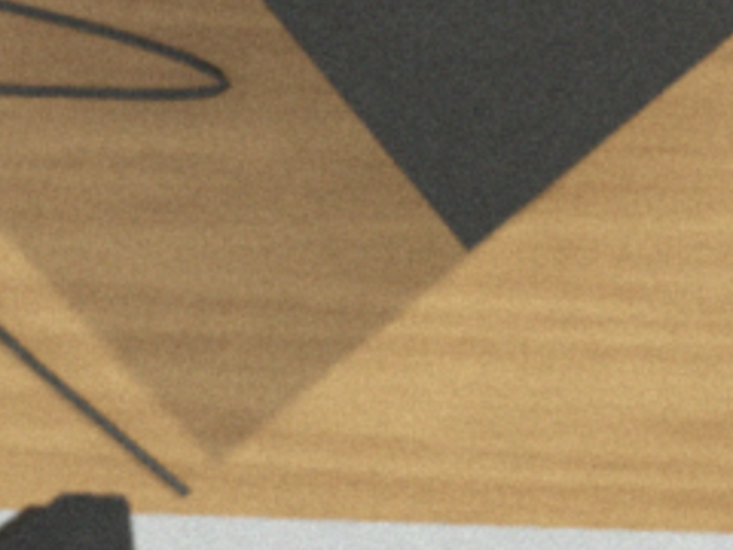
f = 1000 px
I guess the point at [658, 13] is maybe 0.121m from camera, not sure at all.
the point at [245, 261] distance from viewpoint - 0.317m
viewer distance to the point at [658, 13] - 0.196m
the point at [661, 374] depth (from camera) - 0.3m
